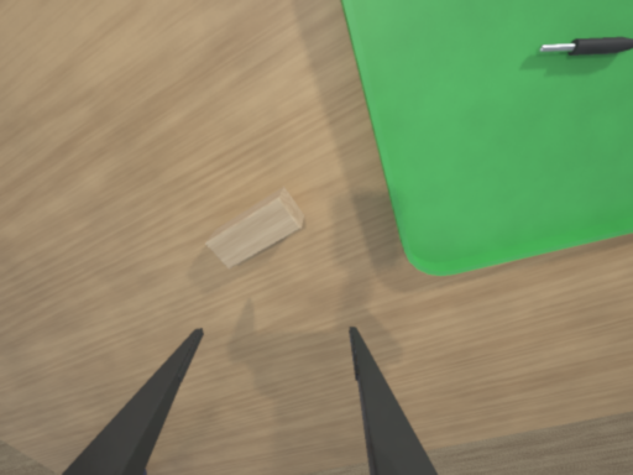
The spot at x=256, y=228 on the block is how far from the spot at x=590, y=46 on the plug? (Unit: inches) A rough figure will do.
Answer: ~9 inches.
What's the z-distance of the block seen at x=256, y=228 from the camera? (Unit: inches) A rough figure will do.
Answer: ~8 inches.
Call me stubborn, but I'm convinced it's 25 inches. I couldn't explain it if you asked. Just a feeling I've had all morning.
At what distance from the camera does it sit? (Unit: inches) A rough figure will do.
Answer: ~8 inches.
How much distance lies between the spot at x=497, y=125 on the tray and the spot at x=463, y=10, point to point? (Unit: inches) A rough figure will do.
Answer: ~3 inches.
